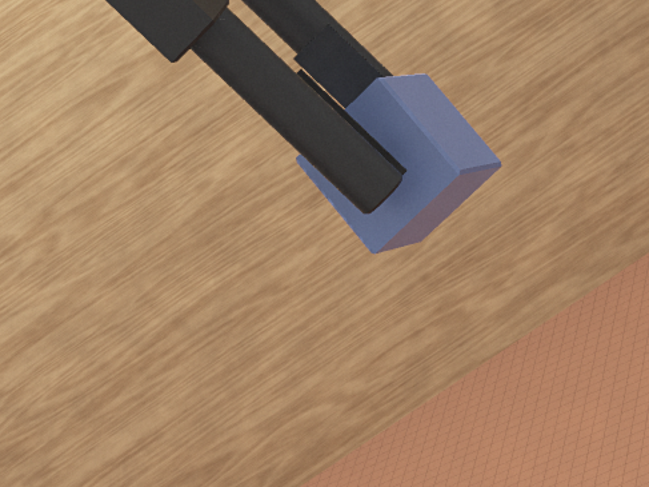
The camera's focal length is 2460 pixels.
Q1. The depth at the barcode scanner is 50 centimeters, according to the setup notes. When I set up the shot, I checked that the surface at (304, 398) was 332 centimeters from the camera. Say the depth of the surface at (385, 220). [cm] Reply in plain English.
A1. The surface at (385, 220) has a depth from the camera of 62.2 centimetres.

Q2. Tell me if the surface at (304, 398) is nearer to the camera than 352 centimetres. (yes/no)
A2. yes

